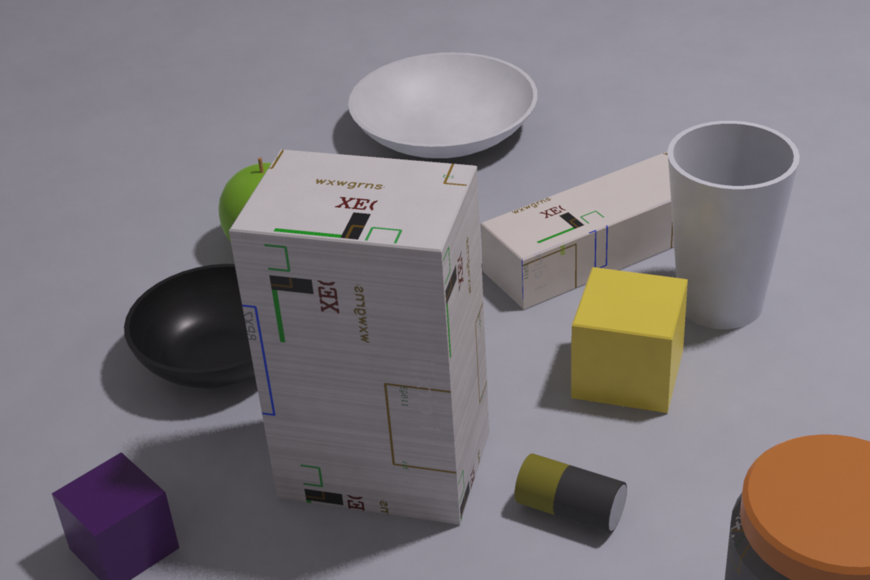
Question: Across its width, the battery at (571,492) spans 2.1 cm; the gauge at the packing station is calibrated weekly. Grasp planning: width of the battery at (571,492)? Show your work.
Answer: Physical size ≈ 2.1 cm, as given
No estimate is needed, so the answer is 2.1 cm.
